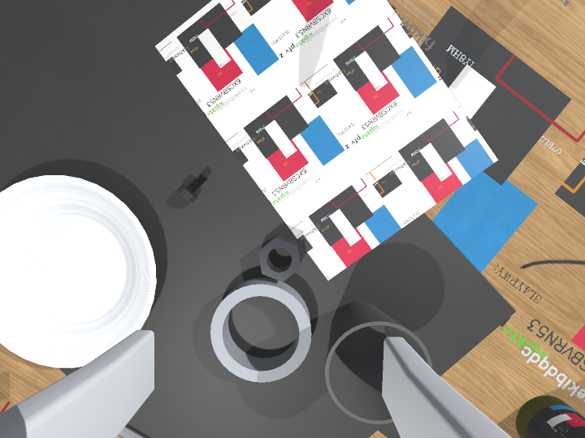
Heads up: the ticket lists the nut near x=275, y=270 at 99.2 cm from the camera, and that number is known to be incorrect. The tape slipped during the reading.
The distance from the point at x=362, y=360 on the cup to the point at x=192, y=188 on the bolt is 24.5 cm.
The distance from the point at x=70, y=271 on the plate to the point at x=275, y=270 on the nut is 21.9 cm.
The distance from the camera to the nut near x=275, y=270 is 29.6 cm.
